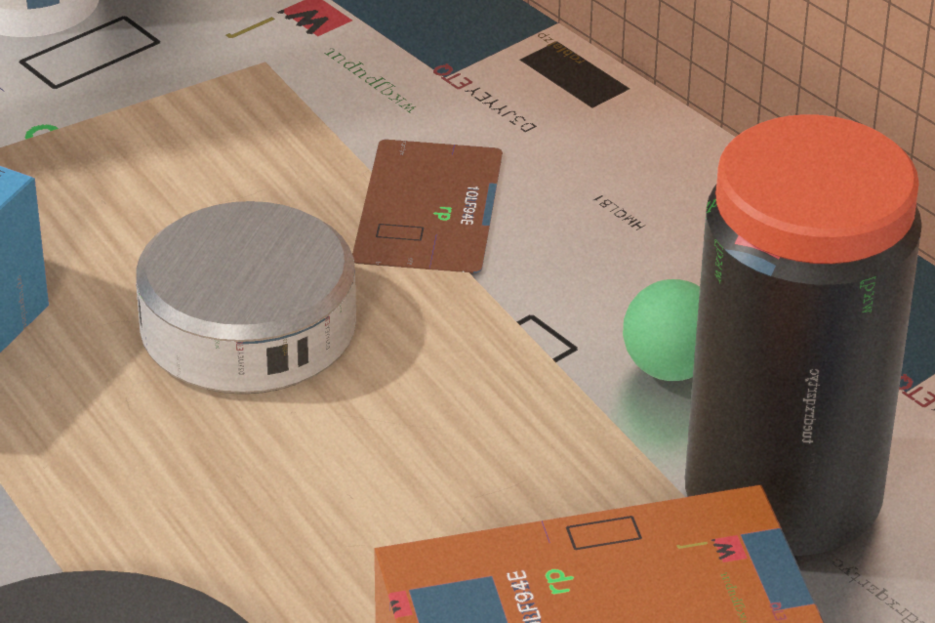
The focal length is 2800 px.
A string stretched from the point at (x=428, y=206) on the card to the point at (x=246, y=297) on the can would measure 12.8 cm.
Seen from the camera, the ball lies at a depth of 107.6 cm.
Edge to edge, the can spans 8.3 cm.
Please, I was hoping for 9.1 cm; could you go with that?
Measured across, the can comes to 8.3 cm.
